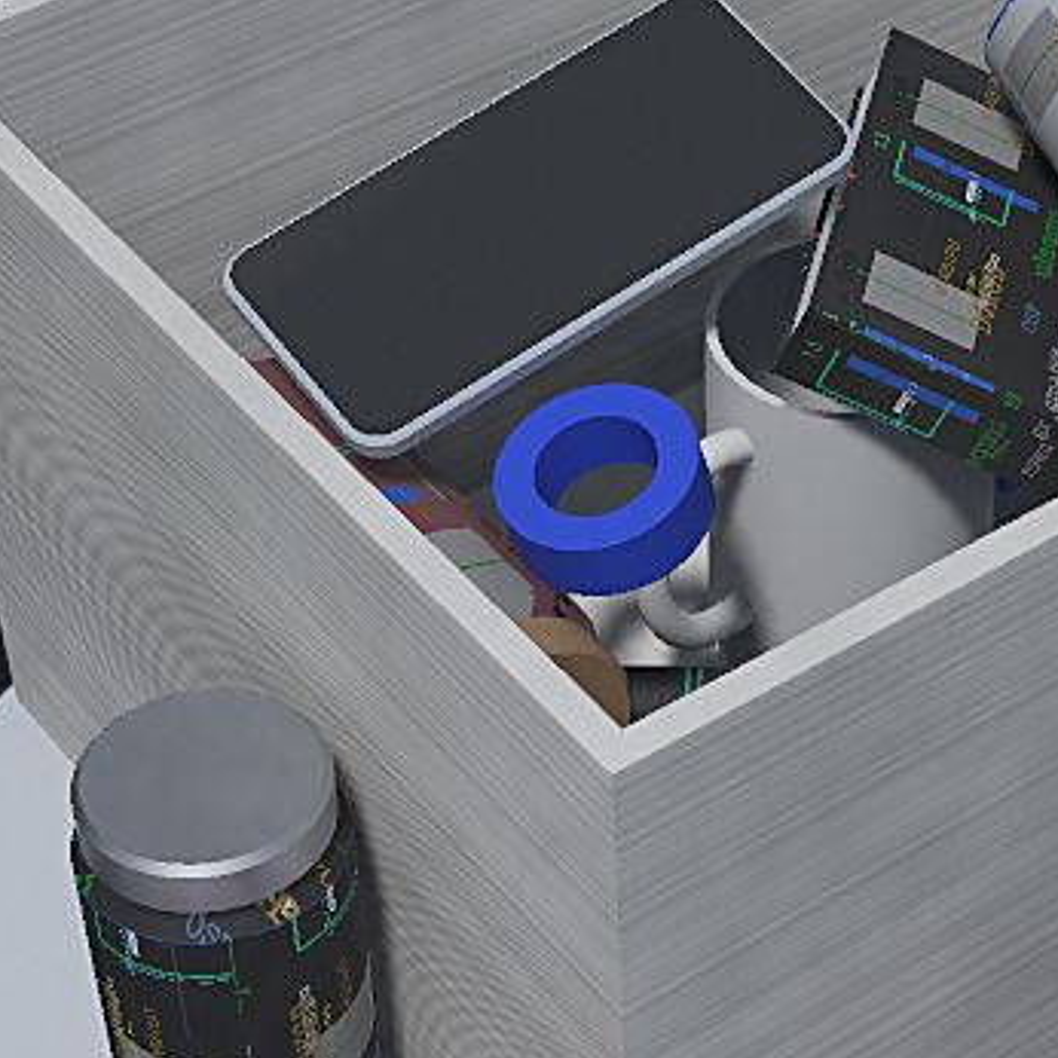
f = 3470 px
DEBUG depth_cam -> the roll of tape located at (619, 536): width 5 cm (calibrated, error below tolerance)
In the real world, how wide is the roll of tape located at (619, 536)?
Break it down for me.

Physical size ≈ 5.0 cm (as stated)
So the width is 5.0 cm.
